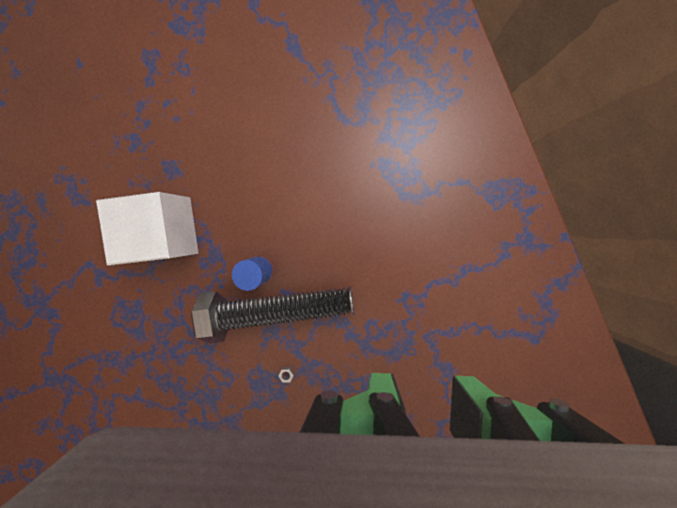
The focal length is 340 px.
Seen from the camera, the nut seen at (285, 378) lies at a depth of 253 mm.
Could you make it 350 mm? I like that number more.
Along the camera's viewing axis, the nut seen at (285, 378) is 253 mm out.
